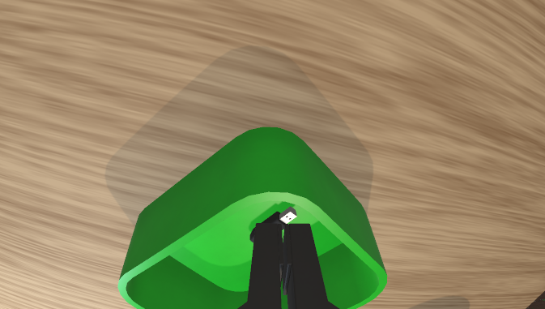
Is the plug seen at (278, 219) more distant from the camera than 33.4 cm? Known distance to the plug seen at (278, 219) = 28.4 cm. No.
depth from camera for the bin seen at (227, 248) Seen from the camera, the bin seen at (227, 248) lies at a depth of 31.6 cm.
